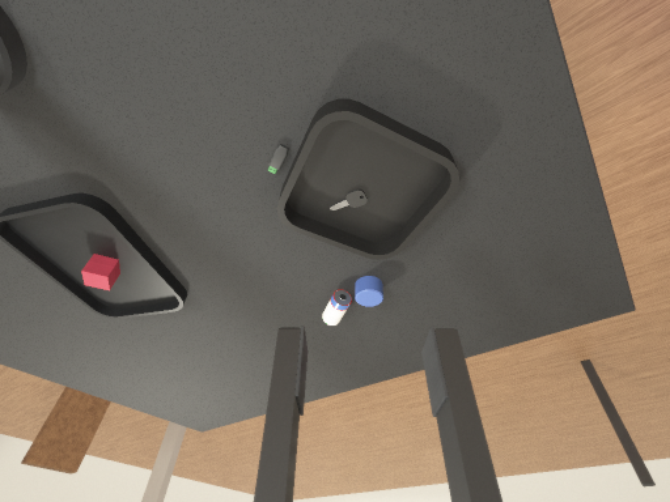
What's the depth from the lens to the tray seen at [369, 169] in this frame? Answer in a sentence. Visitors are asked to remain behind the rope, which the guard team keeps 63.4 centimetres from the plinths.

Relative to the camera, the tray seen at [369, 169] sits at a depth of 32.1 centimetres.

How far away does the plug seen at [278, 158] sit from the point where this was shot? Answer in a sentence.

The distance between the lens and the plug seen at [278, 158] is 31.4 centimetres.

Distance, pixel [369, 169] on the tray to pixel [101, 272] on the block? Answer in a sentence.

A string stretched from pixel [369, 169] on the tray to pixel [101, 272] on the block would measure 33.5 centimetres.

